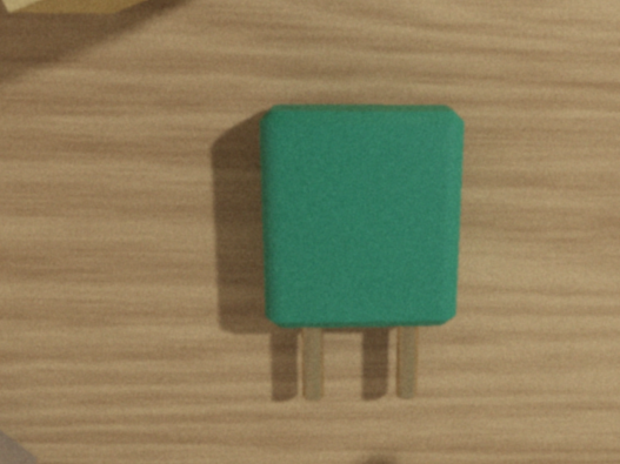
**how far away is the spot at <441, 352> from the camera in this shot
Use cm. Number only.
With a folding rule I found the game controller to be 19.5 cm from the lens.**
15.4

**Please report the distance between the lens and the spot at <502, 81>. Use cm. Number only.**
13.8

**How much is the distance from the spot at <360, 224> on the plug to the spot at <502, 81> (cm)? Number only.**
4

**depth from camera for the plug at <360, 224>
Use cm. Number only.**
13.1

